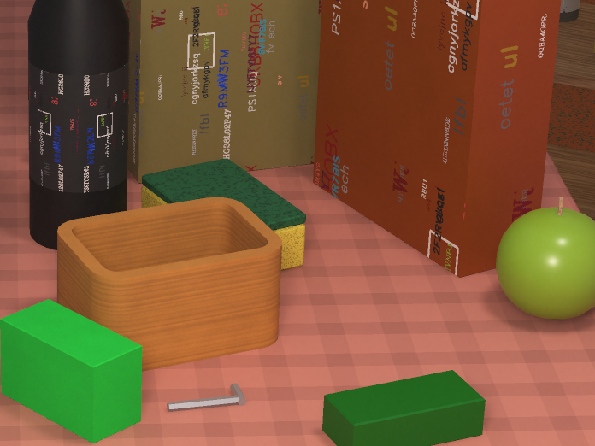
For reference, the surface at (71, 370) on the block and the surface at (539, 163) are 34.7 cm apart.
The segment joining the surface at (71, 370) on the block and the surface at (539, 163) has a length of 34.7 cm.
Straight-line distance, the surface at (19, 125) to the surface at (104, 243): 29 cm.
